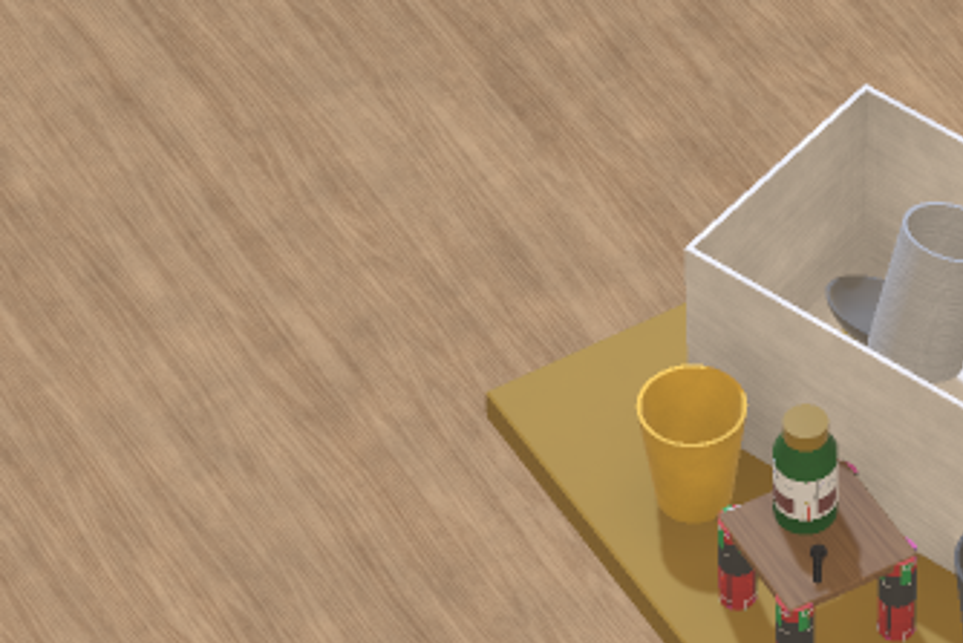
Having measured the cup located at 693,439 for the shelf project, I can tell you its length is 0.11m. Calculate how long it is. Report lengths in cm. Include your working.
Real size = 11.0 cm (your figure)
So the length is 11.0 cm.
